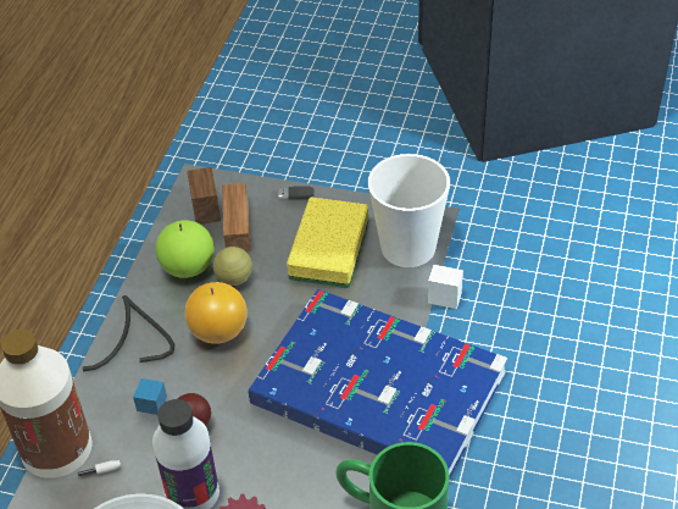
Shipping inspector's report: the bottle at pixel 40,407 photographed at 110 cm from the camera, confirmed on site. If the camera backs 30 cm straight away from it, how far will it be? 140 cm
